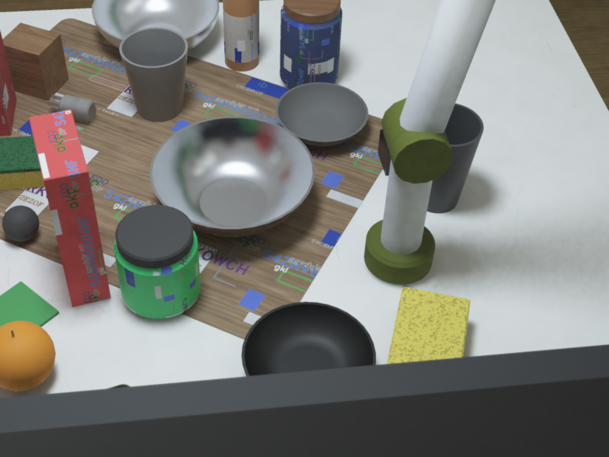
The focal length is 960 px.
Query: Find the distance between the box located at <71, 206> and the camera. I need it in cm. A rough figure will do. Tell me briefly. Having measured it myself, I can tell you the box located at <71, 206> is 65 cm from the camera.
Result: Depth: 65 cm.
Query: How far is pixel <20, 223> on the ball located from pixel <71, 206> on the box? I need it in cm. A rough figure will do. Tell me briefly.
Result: Straight line: 12 cm.
